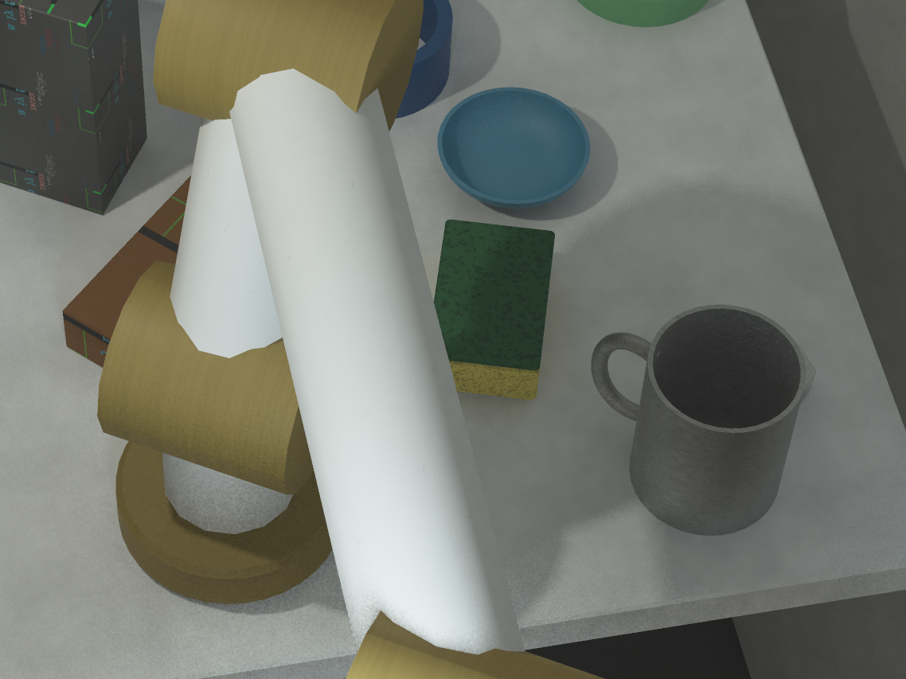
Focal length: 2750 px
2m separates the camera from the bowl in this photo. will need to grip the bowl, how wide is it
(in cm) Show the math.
Distance from the camera: about 200.0 cm, as given
Endpoints: (438, 147), (589, 147)
Apparent span = 589 - 438 = 151 px
Real span = distance from the camera * apparent span / focal length = 200.0 * 151 / 2750 = 11.0 cm
